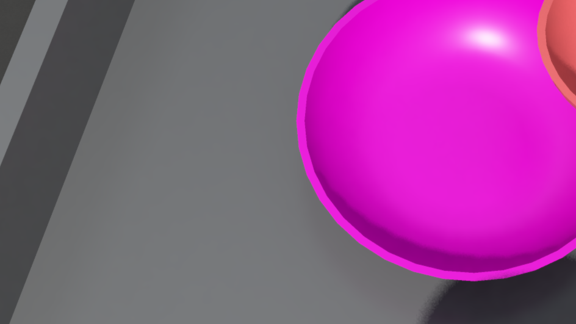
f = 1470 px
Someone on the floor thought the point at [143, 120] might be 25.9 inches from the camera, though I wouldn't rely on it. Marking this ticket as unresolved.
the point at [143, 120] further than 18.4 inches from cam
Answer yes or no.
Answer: Yes.
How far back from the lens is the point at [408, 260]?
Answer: Around 20.4 inches.
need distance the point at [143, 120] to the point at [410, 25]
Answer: Around 4.4 inches.
